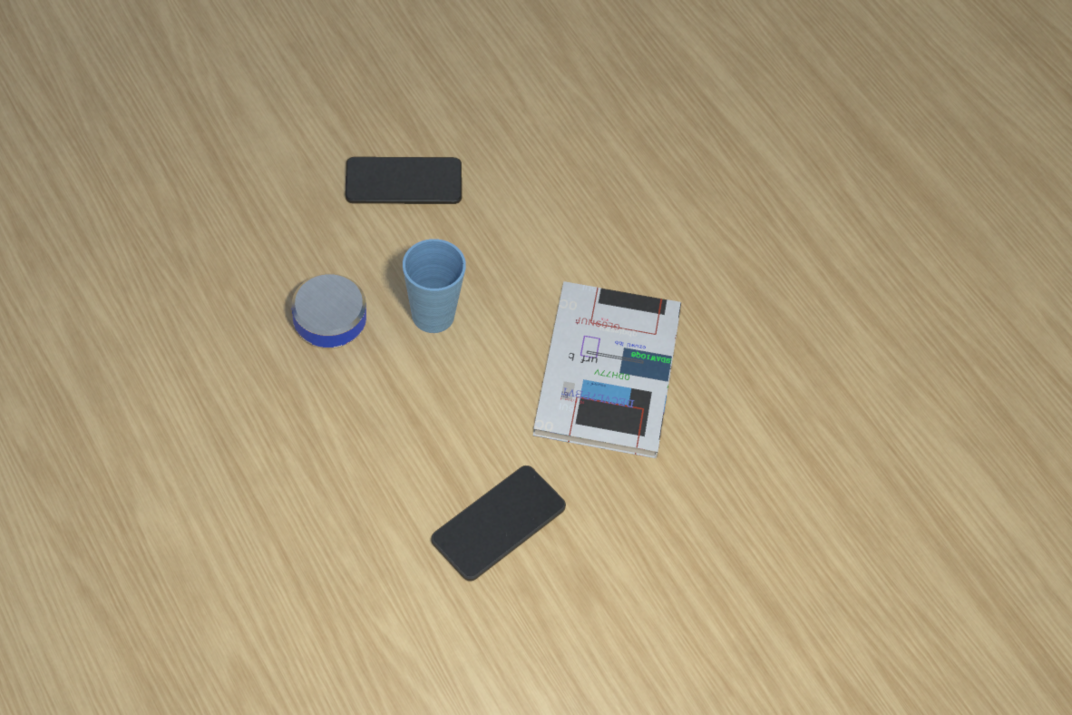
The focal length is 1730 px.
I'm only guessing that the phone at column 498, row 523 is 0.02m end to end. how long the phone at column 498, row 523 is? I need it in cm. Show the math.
Distance from the camera ≈ 185.8 cm
Edges: (448, 560), (548, 483)
Size in the image = sqrt((548 - 448)^2 + (560 - 483)^2) = 126 px
True size = distance from the camera * size in the image / focal length = 185.8 * 126 / 1730 = 13.5 cm
